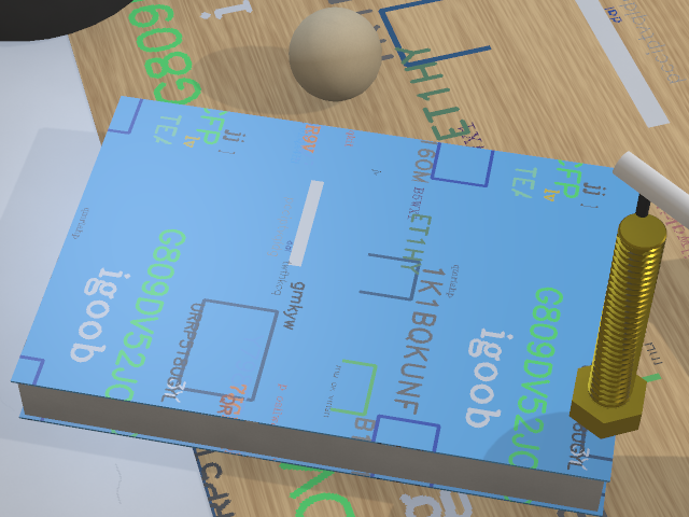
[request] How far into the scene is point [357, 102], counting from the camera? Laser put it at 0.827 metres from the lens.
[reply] 0.827 metres
